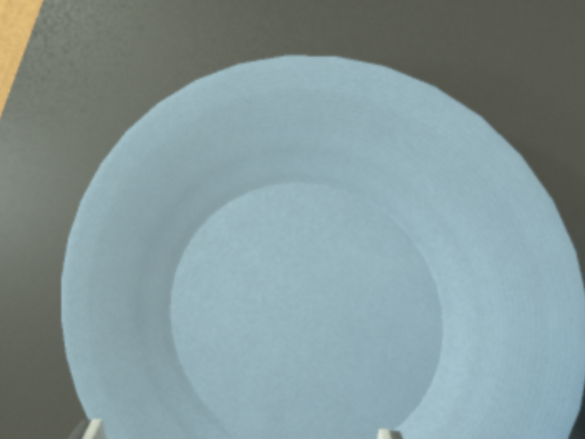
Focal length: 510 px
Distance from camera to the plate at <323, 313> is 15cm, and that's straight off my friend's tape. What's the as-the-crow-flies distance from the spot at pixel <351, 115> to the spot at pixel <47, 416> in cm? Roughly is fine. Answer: 15cm
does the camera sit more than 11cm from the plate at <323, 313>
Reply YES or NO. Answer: YES
